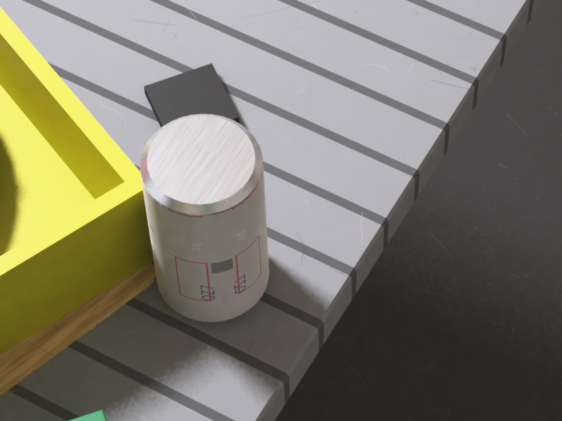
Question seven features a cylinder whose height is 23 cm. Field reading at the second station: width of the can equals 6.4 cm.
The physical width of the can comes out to 6.4 cm.
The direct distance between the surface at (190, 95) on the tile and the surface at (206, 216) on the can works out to 19.5 cm.
